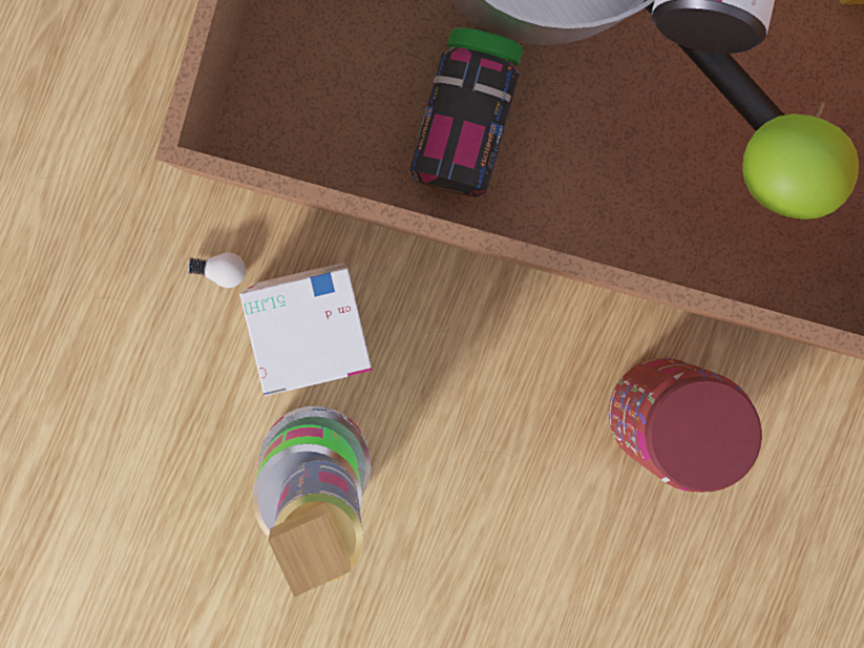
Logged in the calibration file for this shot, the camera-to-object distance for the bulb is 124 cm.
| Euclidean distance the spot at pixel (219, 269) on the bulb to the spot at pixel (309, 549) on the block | 37 cm |
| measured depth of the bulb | 124 cm |
